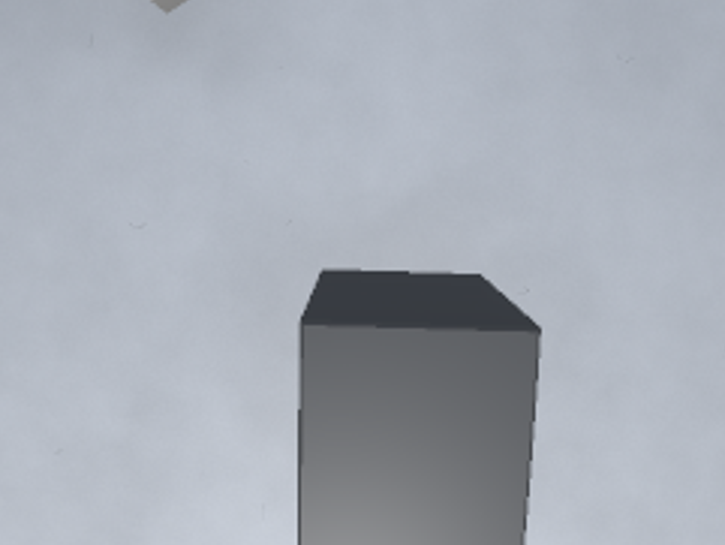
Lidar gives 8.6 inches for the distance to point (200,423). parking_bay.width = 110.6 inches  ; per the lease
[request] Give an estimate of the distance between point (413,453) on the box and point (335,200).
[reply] Straight line: 3.4 inches.
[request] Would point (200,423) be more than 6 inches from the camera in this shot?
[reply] Yes.
